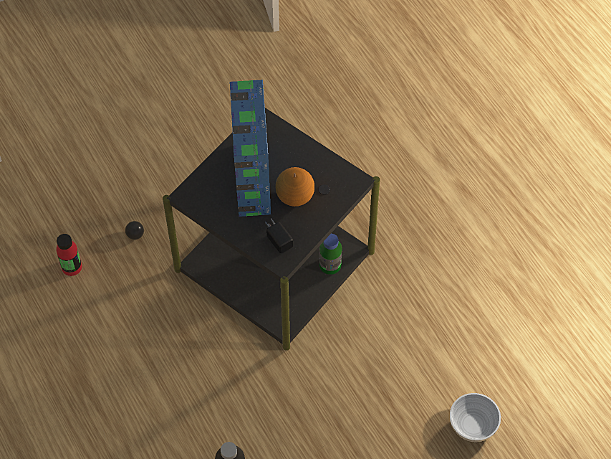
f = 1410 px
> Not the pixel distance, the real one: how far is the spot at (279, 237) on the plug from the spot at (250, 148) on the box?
0.7 feet.
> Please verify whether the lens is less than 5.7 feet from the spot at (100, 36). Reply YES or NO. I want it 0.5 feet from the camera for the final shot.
NO.
